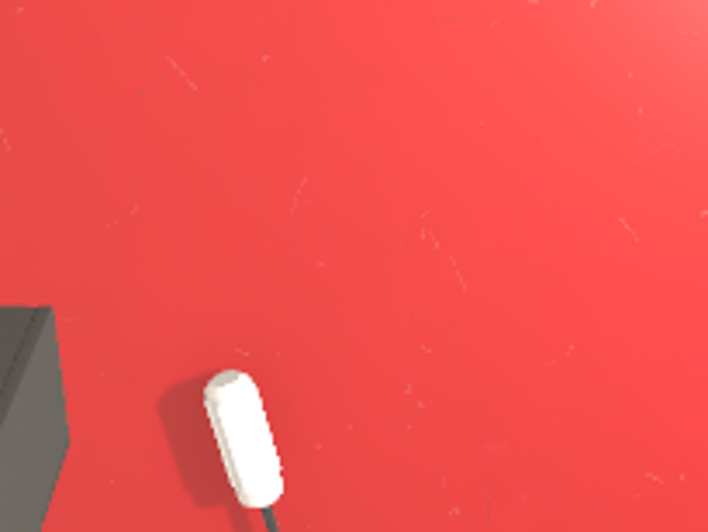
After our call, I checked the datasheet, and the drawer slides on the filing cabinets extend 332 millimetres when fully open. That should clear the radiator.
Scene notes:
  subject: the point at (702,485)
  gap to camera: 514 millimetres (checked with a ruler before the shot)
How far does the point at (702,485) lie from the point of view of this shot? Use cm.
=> The depth is 51.4 centimeters.
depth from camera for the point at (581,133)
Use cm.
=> 44.4 centimeters.
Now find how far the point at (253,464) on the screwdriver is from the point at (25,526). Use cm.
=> It comes to 32.5 centimeters.
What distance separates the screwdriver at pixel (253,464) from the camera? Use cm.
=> The depth is 45.8 centimeters.
